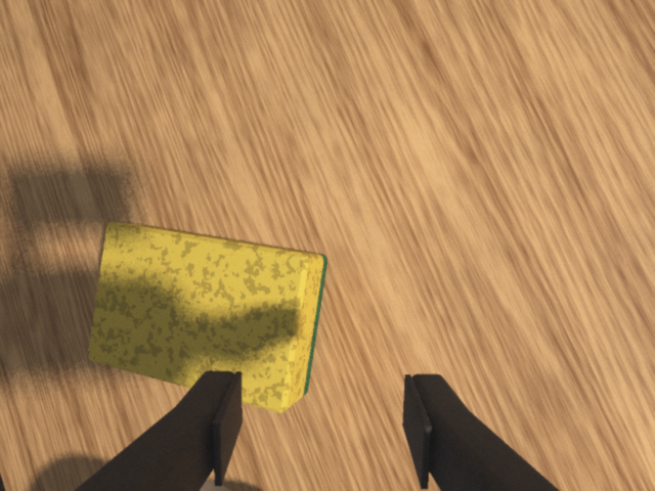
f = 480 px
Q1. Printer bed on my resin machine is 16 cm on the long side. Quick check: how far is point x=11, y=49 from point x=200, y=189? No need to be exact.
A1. 17 cm

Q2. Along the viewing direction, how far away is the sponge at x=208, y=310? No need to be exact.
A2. 23 cm

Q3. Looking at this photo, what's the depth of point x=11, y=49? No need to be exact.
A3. 31 cm

